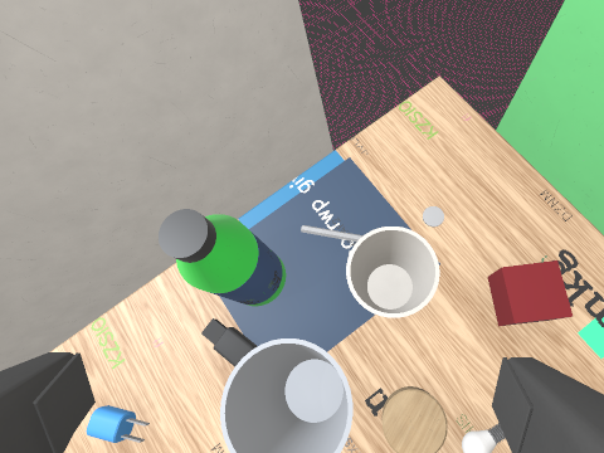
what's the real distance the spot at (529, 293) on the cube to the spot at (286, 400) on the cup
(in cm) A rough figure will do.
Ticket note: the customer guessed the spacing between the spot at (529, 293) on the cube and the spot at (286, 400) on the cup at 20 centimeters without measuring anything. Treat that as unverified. 22
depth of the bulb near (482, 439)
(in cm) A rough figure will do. 29
